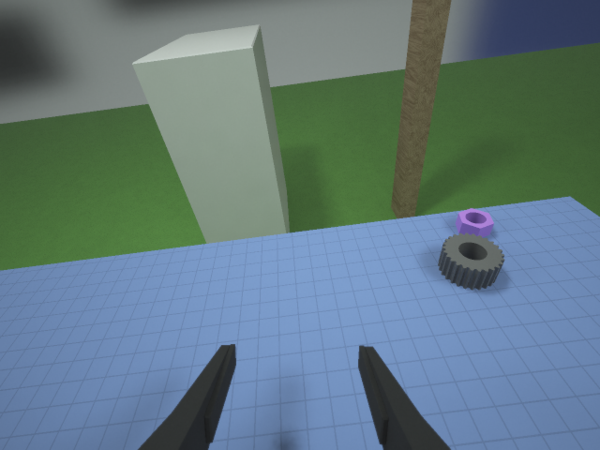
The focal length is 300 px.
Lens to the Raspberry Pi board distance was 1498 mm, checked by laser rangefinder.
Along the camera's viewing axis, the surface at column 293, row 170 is 2184 mm out.
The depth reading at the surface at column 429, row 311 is 161 mm.
